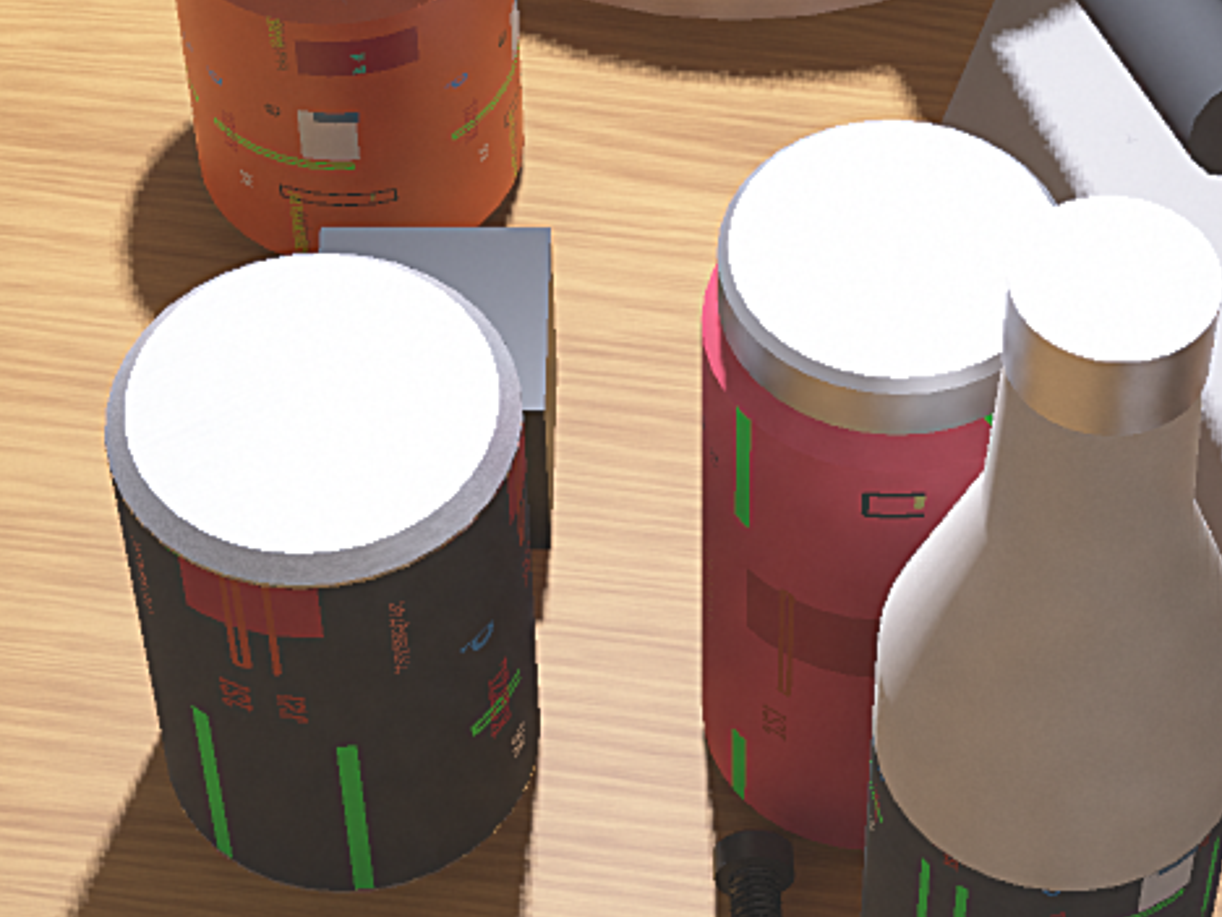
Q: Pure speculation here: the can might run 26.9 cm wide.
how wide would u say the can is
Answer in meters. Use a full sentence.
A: The can measures 0.072 metres across.
